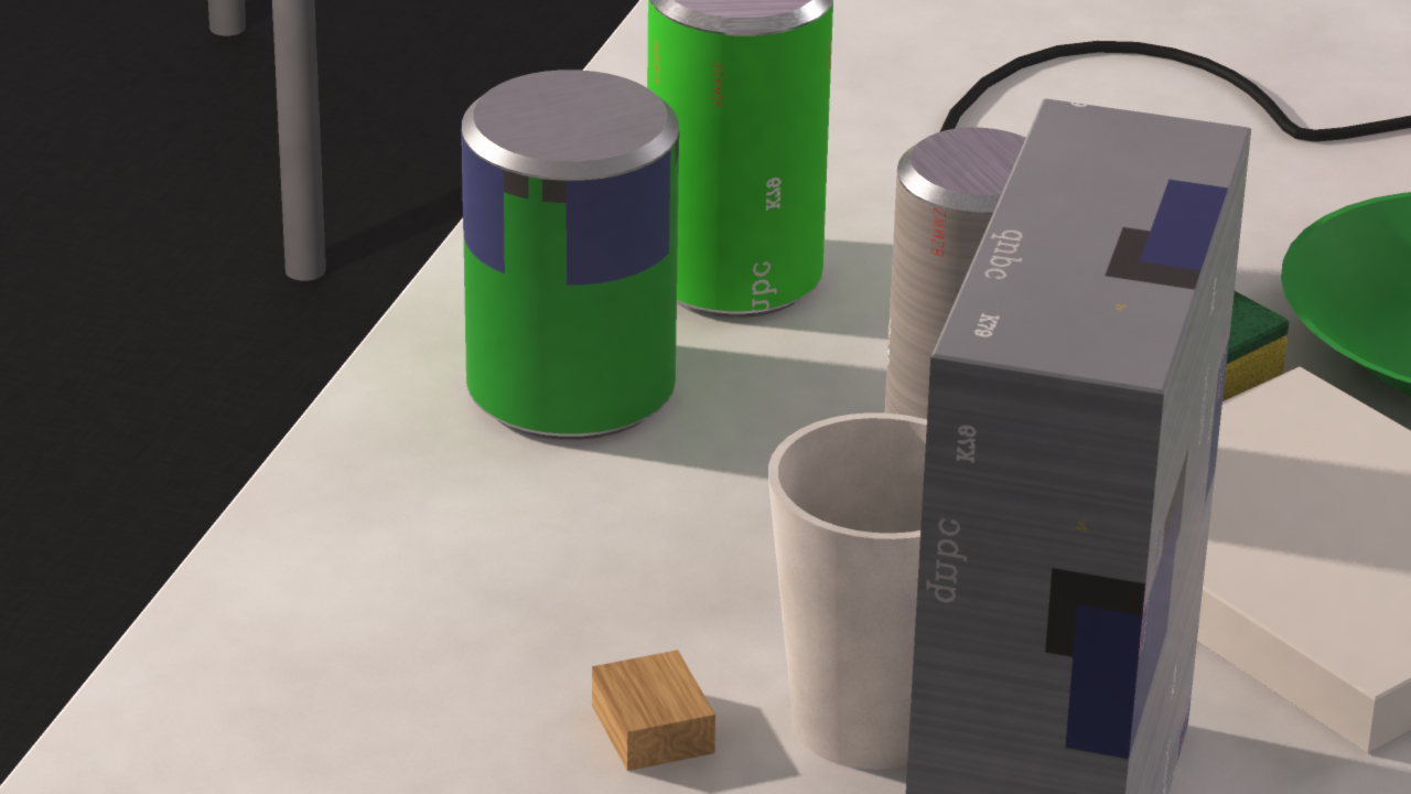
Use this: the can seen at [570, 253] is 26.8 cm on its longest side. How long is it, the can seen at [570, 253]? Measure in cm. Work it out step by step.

Real size = 26.8 cm, as given
So the length is 26.8 cm.
